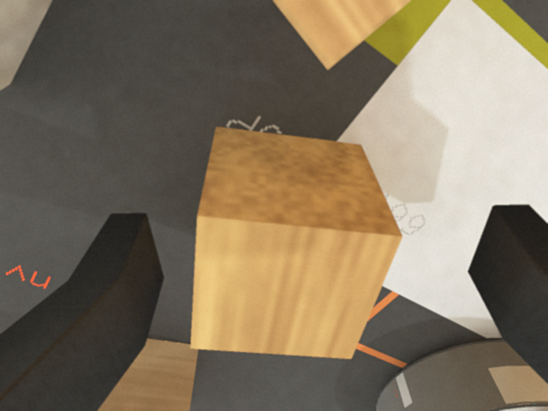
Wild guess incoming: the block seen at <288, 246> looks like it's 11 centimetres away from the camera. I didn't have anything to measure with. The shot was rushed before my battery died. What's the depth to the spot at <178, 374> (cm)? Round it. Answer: 15 centimetres.
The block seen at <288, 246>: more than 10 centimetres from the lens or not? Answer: No.
